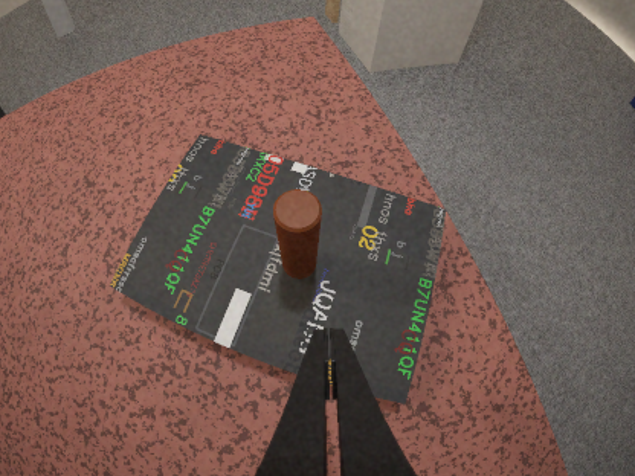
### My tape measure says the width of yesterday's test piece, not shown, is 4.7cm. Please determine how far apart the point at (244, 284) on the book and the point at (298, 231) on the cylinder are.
About 8.8cm.

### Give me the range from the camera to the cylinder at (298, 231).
Maybe 15.2cm.

